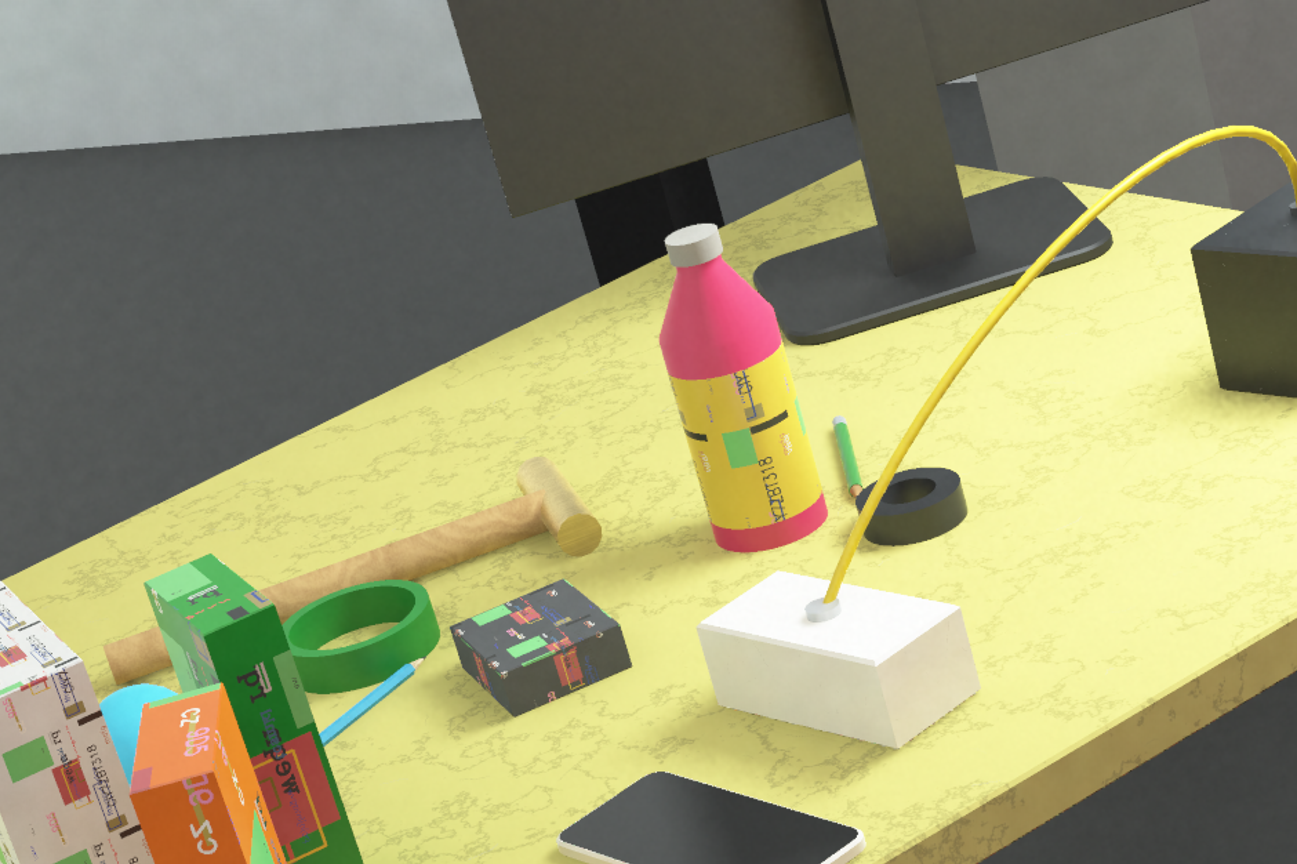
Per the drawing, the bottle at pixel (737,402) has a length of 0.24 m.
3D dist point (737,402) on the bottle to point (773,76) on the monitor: 0.5 m
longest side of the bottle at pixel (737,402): 0.24 m
